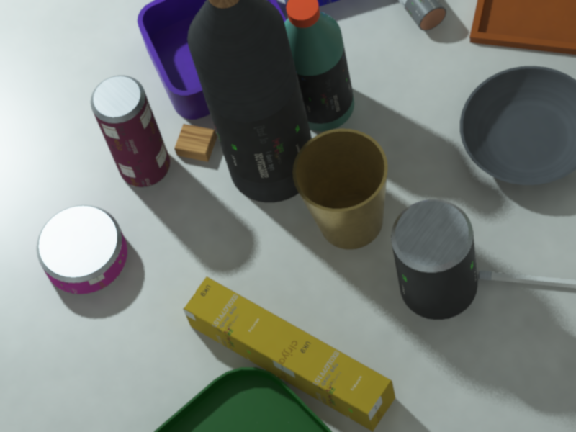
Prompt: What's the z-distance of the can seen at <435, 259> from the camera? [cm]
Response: About 160 centimetres.

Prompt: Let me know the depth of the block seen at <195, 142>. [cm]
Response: About 180 centimetres.

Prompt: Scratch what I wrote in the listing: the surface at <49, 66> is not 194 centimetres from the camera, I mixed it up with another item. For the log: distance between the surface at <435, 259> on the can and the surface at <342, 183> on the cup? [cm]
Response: About 18 centimetres.

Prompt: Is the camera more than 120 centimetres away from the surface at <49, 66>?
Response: Yep.

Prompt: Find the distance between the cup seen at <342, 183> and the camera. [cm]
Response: About 175 centimetres.

